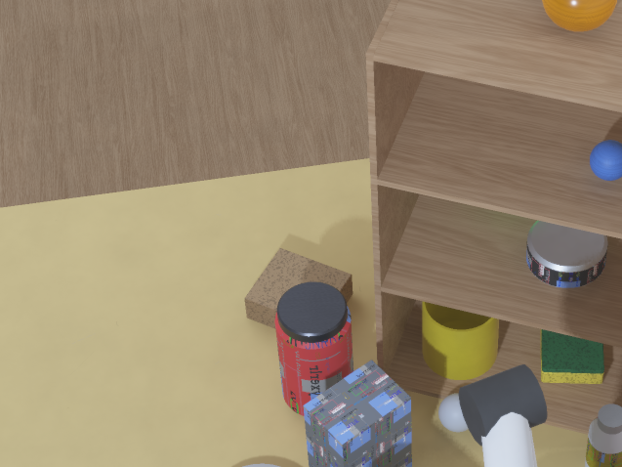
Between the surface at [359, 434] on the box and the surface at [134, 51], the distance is 6.3 feet.
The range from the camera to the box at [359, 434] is 5.8 feet.
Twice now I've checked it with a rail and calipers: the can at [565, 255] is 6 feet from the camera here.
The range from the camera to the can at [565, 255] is 6 feet.
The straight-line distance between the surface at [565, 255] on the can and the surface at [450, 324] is 0.8 feet.
